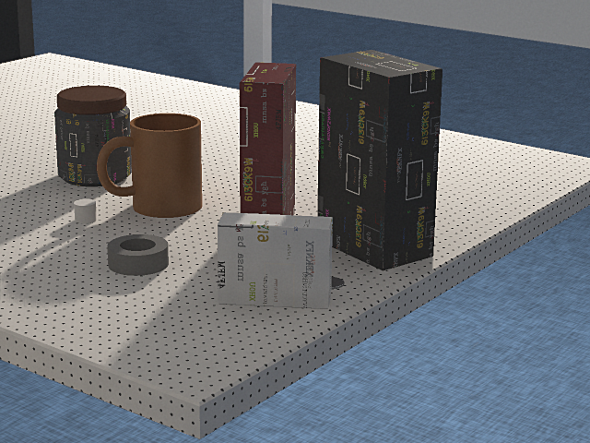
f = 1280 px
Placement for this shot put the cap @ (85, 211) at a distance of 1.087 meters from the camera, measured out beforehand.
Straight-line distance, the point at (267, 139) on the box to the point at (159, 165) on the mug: 0.117 meters.
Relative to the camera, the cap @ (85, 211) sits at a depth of 1.087 meters.
